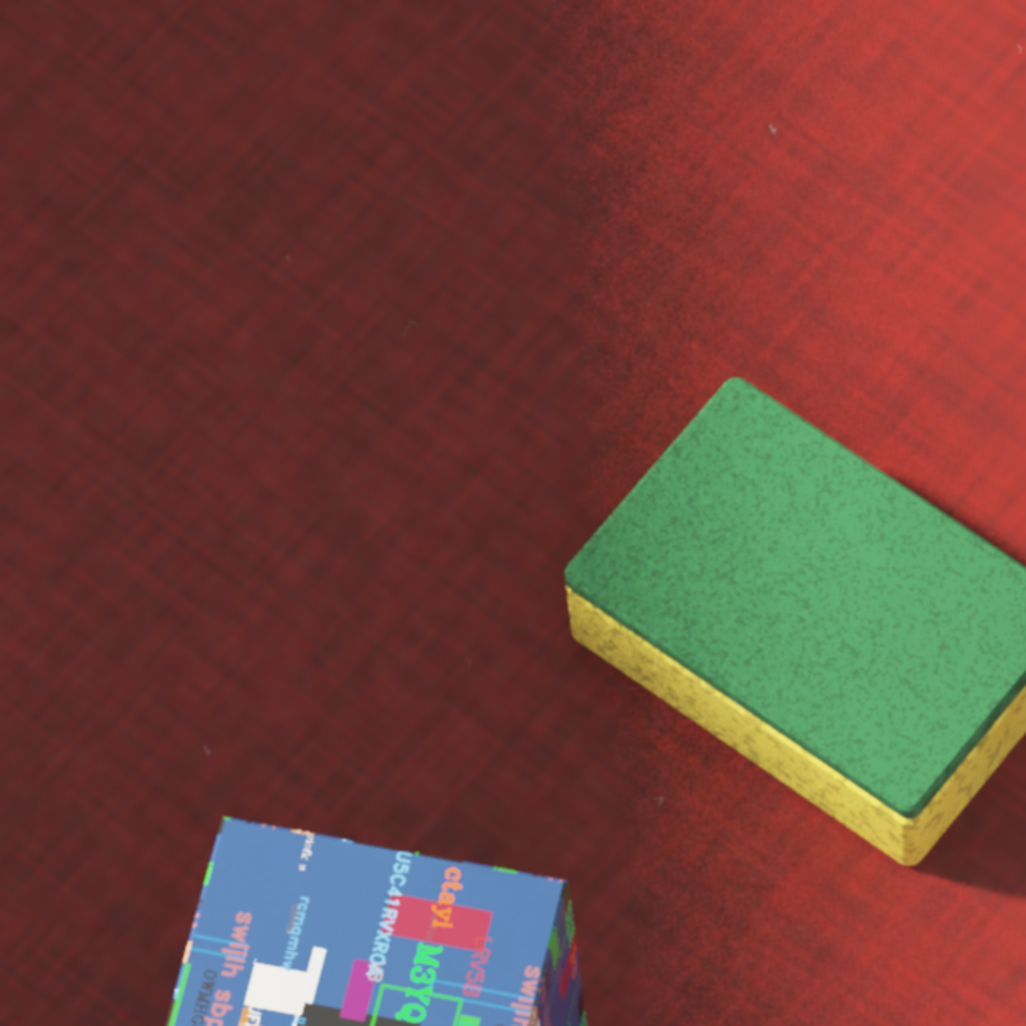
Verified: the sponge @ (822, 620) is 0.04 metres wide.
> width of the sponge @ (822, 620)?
0.04 metres
